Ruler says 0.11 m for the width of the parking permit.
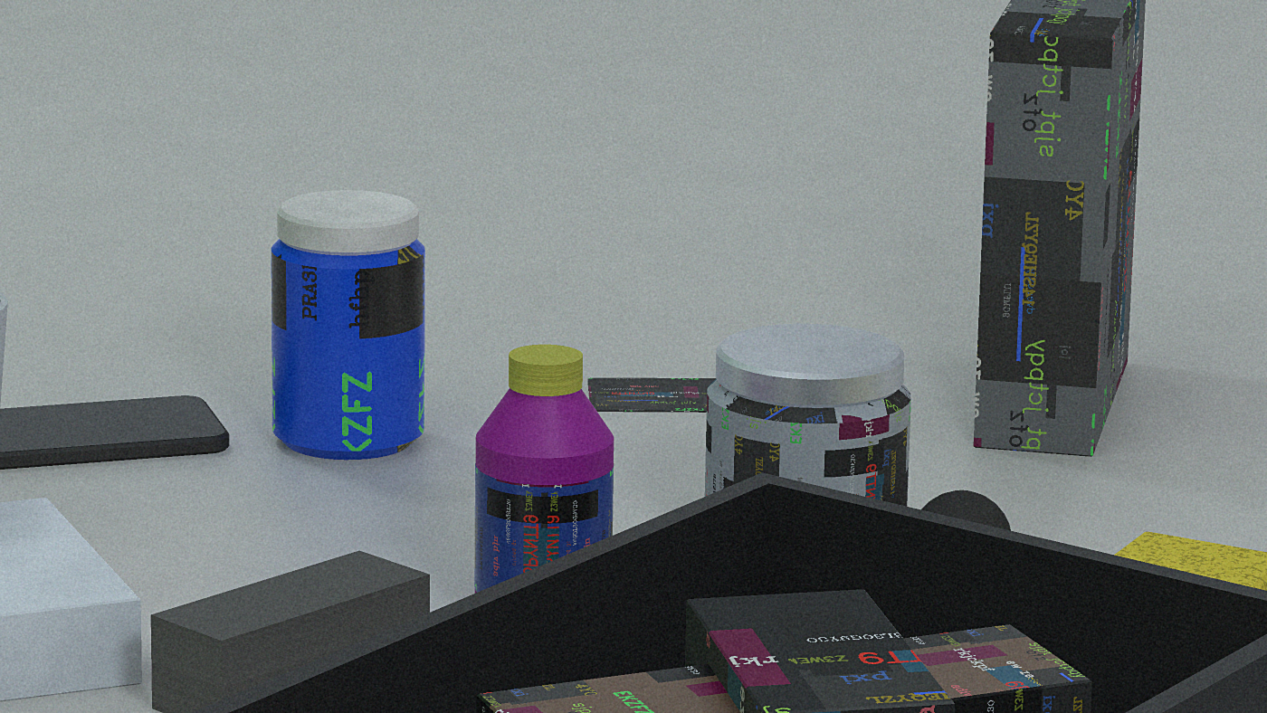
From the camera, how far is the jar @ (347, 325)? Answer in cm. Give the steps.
Actual span ≈ 6.9 cm
Opposite edges: (271, 324), (423, 324)
Span in pixels = 423 - 271 = 152 px
Focal length ≈ 4470 px
Distance from the camera = focal length · actual span / span in pixels = 4470 · 6.9 / 152 = 202.9 cm
